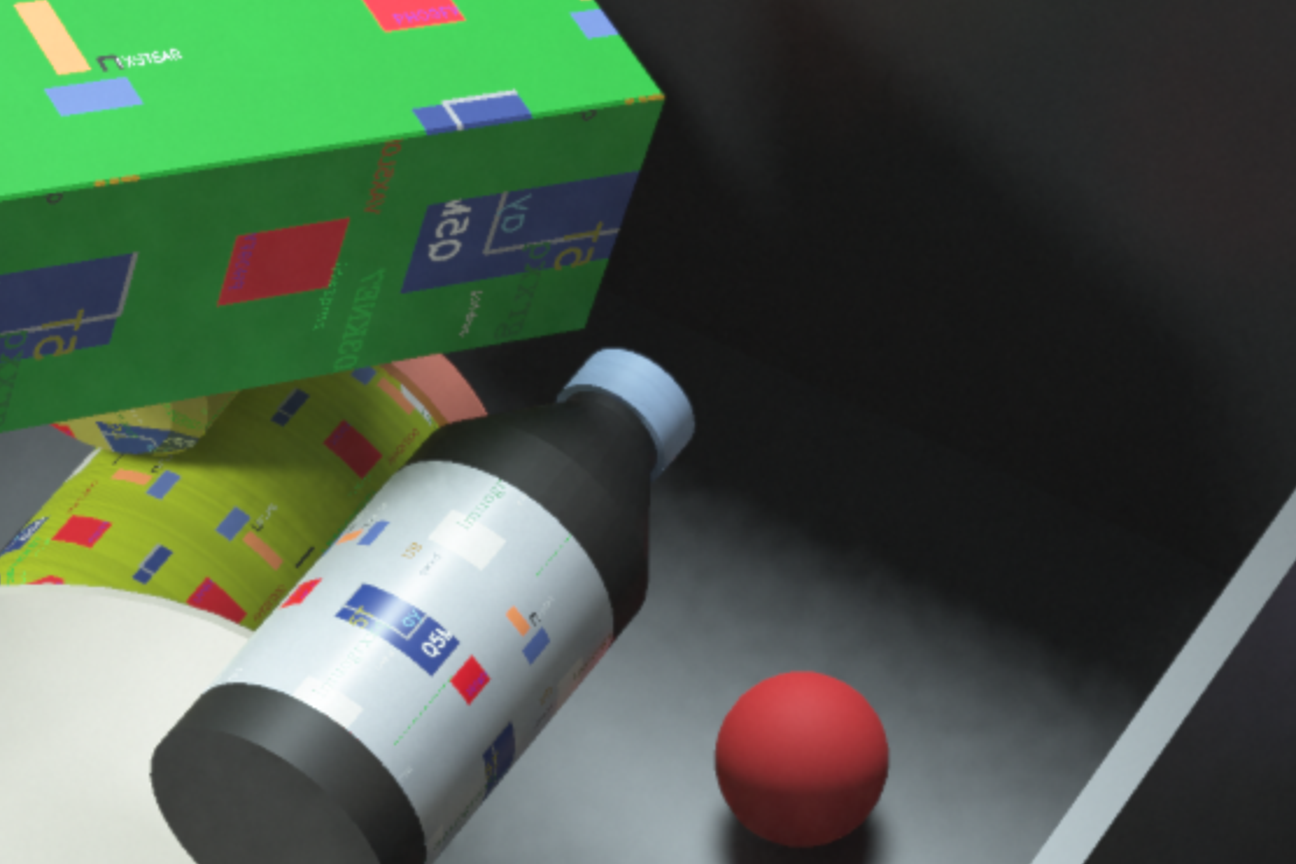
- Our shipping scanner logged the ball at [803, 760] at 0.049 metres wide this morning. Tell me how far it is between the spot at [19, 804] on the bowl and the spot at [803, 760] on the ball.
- 0.22 metres
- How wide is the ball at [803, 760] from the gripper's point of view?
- 0.049 metres
